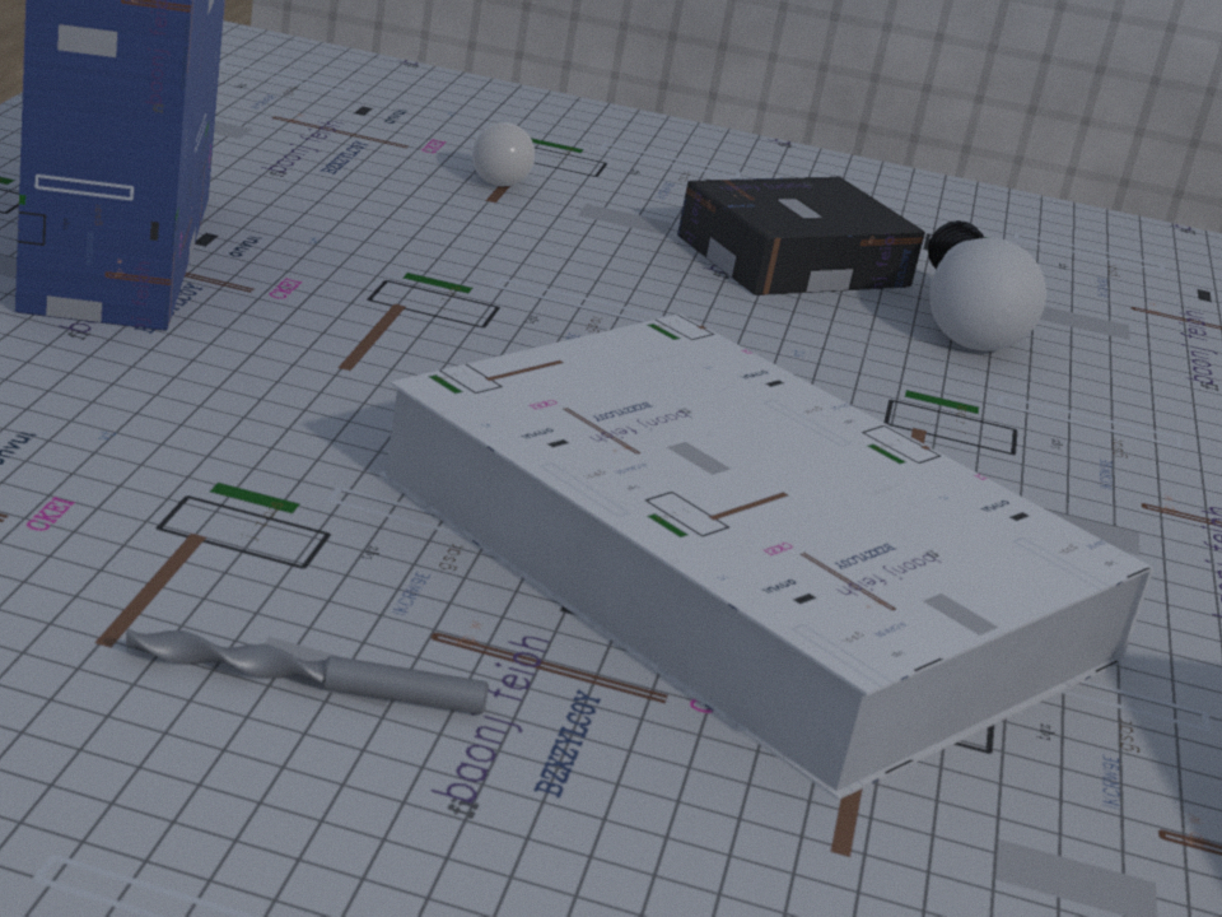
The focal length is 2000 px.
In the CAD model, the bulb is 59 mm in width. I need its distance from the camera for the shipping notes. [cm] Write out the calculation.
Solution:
Real span ≈ 5.9 cm (given)
Opposite edges: (936, 270), (1039, 318)
Span in pixels = √((1039 - 936)² + (318 - 270)²) = 114 px
Depth = focal length · real span / span in pixels = 2000 · 5.9 / 114 = 103.5 cm
